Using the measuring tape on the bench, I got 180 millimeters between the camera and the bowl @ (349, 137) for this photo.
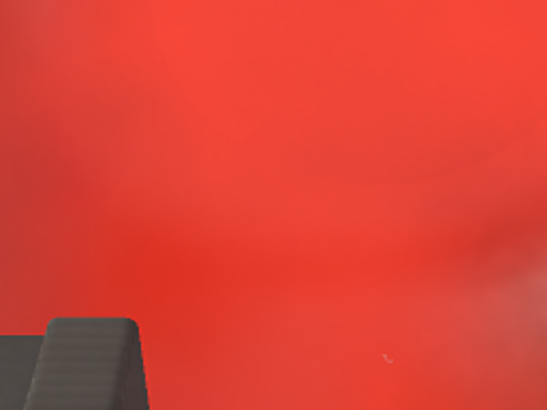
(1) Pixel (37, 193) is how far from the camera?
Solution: 174 millimeters
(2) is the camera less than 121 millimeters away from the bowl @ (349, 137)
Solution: No
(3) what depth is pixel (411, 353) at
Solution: 191 millimeters
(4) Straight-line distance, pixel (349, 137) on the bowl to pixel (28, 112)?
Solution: 51 millimeters
